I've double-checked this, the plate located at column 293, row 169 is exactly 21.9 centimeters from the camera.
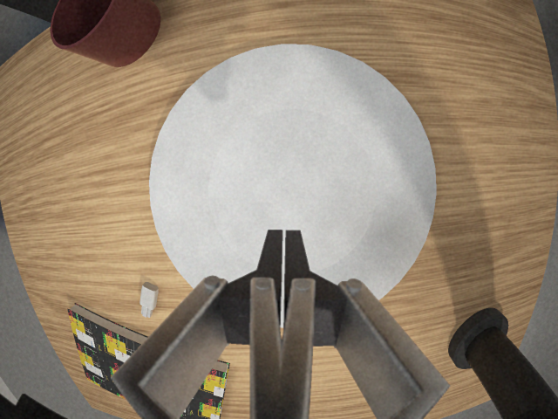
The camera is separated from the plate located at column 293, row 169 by 21.9 centimeters.
